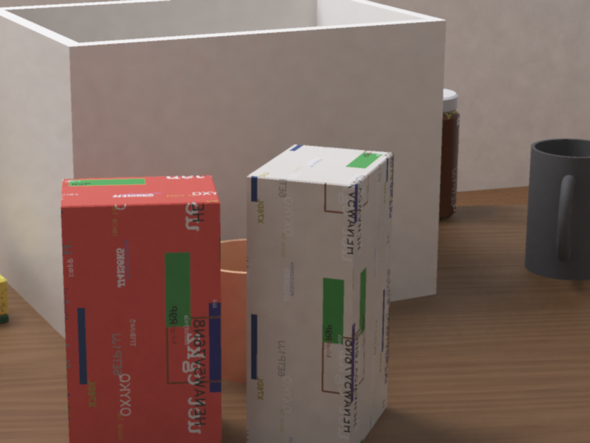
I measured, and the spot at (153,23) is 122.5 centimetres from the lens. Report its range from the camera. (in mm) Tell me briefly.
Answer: Using the given value, 1225 mm.
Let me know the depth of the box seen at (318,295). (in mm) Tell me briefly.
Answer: The depth is 868 mm.
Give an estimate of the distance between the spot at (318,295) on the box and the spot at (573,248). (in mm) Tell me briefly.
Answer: Straight line: 413 mm.
